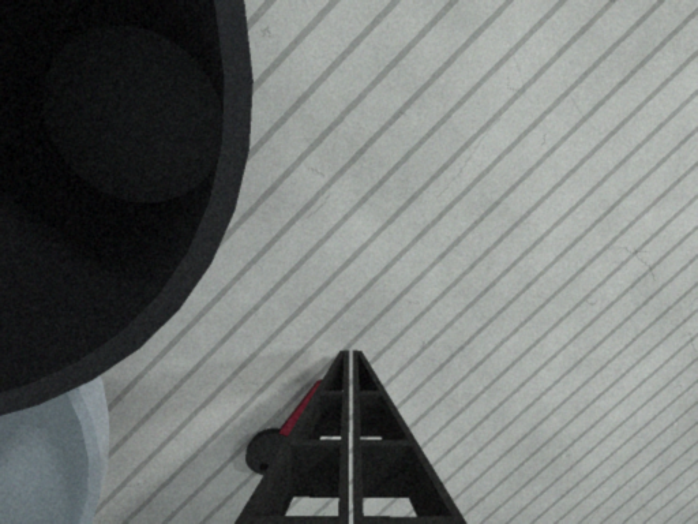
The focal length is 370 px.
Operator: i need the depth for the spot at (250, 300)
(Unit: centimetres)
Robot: Roughly 14.5 centimeters.
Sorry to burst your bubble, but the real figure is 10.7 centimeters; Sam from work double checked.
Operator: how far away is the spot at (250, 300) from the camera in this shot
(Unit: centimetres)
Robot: 10.7 centimeters.
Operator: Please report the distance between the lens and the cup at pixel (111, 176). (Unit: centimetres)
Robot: Roughly 8.9 centimeters.
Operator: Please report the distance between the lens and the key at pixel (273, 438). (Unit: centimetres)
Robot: Roughly 11.9 centimeters.
